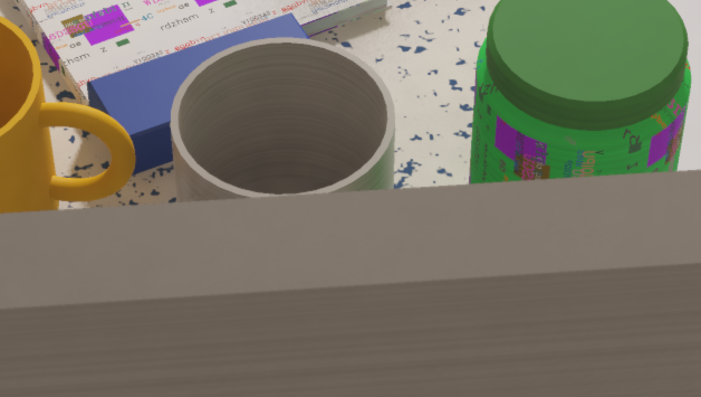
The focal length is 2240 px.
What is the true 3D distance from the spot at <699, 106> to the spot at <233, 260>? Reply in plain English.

It comes to 157.8 cm.

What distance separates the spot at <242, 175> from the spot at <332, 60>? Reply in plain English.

7.8 cm or so.

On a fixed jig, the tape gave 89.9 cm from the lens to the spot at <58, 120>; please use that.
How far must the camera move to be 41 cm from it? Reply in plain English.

Going by the figure you gave, it's 48.9 cm.

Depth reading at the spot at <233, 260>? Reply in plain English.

It's 35.9 cm away.

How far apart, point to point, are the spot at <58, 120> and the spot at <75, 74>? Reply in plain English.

It comes to 9.9 cm.

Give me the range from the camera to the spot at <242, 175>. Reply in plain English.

That's 95.3 cm.

